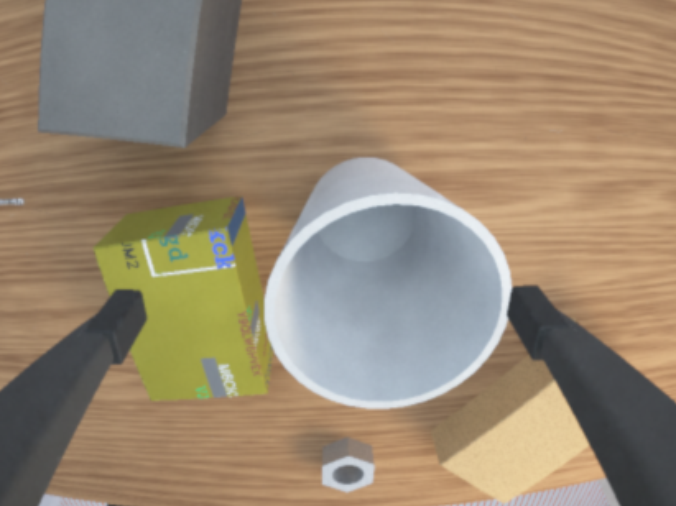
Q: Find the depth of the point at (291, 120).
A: 20.9 centimetres
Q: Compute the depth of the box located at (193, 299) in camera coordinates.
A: 19.6 centimetres
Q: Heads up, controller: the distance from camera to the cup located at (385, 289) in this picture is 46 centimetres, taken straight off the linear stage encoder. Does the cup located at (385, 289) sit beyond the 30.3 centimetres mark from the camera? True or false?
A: true
